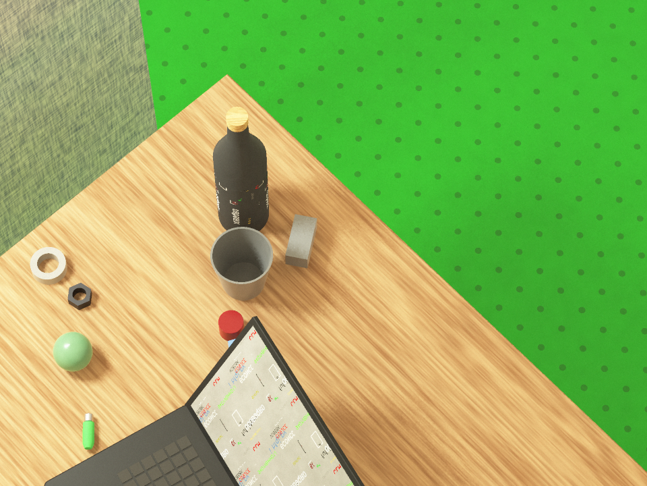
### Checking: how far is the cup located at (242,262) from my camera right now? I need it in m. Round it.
2.9 metres

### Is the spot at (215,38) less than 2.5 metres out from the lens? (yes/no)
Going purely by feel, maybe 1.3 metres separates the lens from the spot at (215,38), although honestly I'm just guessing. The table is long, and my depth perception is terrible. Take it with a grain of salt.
No

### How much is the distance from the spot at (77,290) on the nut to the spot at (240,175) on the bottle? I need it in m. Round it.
0.3 metres

